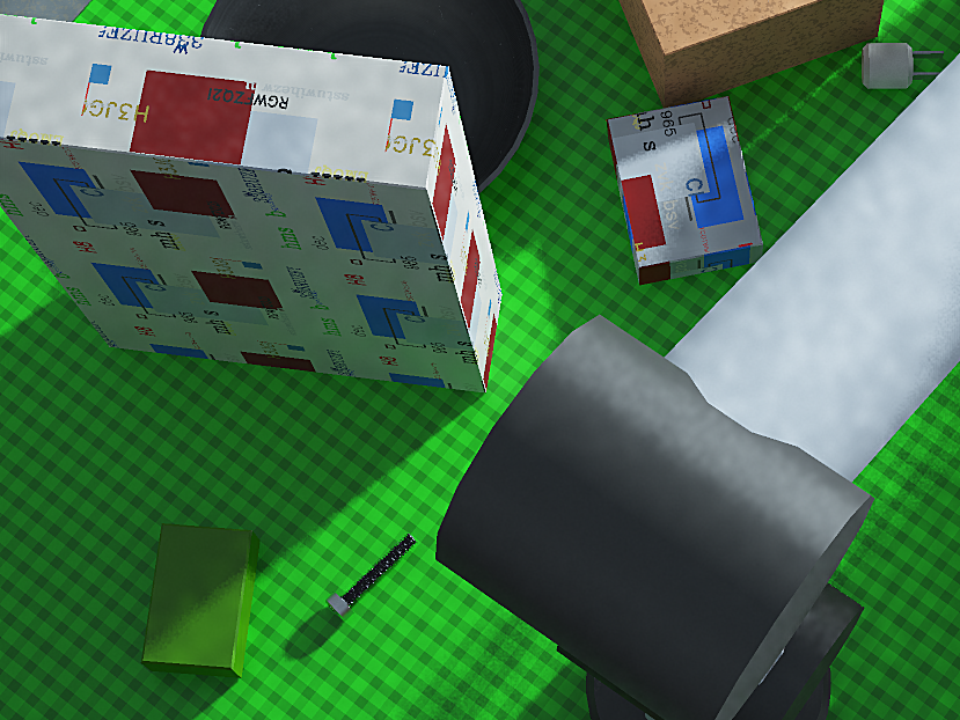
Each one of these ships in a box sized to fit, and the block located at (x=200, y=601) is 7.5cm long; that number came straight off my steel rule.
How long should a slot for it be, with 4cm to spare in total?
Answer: 11.5cm
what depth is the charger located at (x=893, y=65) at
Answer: 129.6cm
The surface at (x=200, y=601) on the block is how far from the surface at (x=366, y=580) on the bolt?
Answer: 8.4cm
